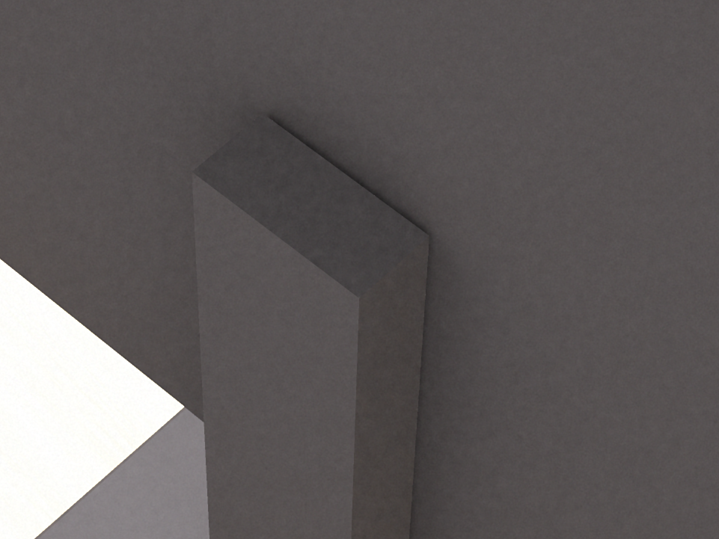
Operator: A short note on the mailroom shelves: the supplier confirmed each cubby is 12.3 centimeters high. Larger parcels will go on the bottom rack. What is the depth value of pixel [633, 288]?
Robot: around 62.6 centimeters
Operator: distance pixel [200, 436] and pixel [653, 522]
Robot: around 29.8 centimeters
